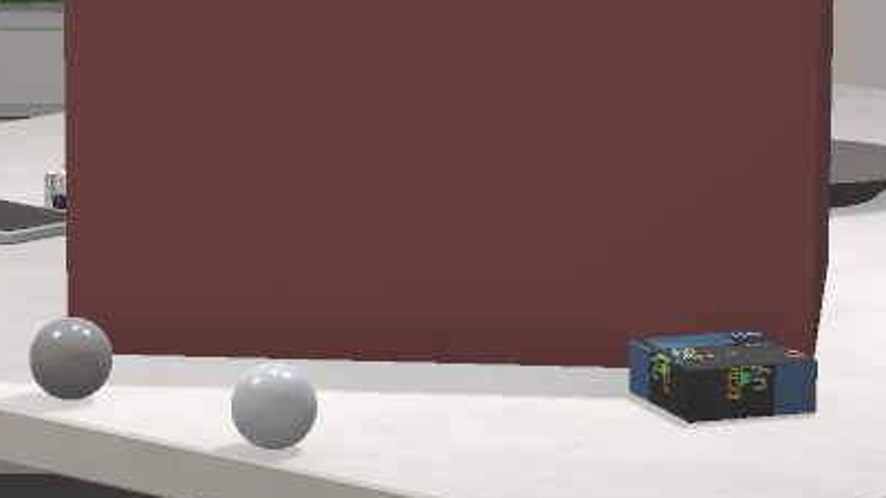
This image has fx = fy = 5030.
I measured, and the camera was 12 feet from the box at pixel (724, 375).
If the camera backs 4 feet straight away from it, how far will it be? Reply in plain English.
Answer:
That comes to 16 feet.
